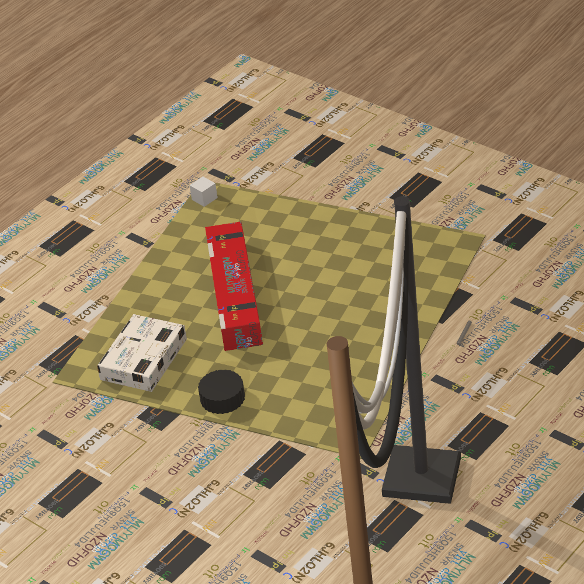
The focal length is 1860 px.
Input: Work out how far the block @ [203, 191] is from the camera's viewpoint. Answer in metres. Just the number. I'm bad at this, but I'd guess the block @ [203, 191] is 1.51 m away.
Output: 2.39
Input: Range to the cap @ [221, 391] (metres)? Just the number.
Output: 2.11
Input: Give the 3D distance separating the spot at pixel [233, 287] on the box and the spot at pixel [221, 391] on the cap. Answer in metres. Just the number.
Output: 0.16
